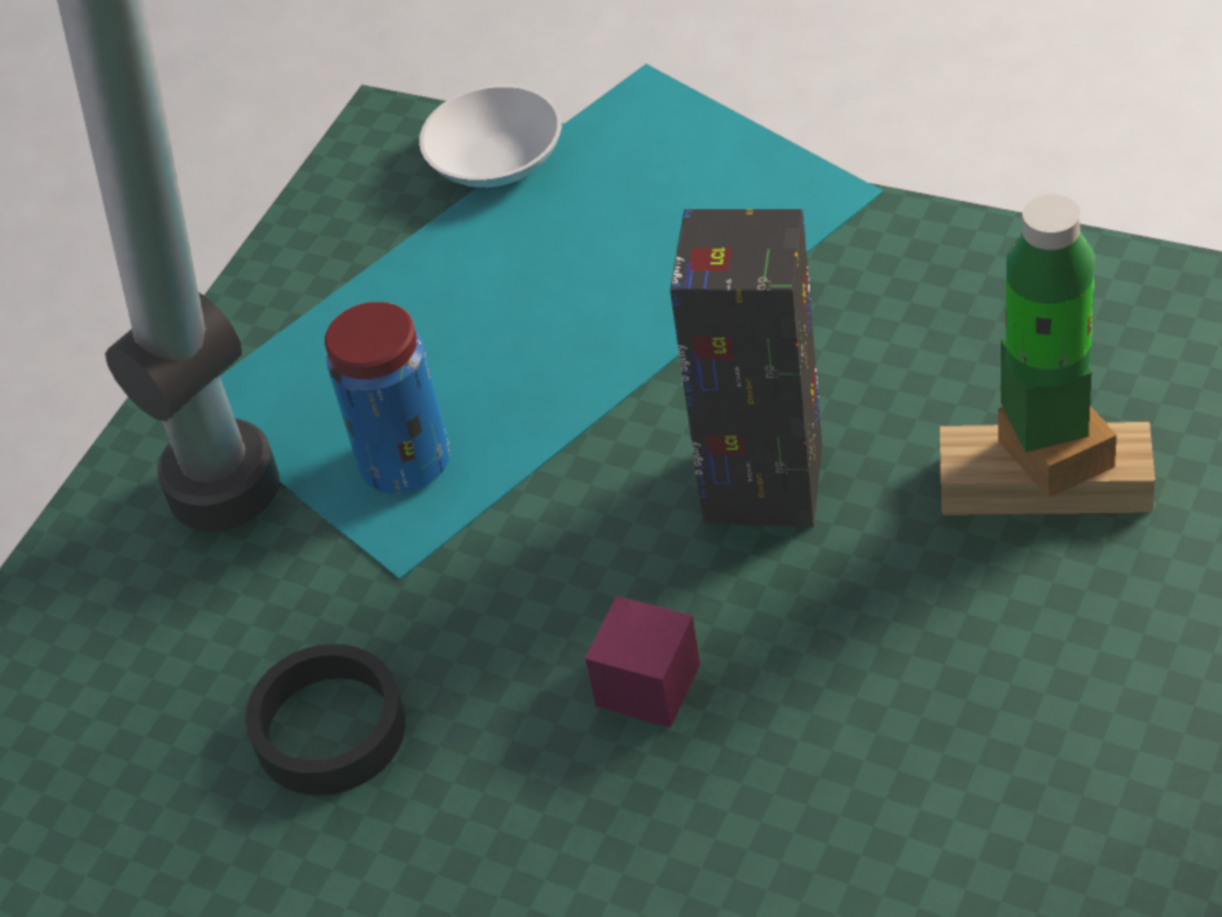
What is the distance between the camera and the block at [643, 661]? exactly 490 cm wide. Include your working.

490 cm can't be right, so I'll go by the picture.
Physical size ≈ 6.5 cm
Edge pixels: (591, 646), (695, 675)
Size in pixels = √((695 − 591)² + (675 − 646)²) = 108 px
Focal length ≈ 2290 px
Depth = focal length × physical size ÷ size in pixels = 2290 × 6.5 ÷ 108 = 137.8 cm
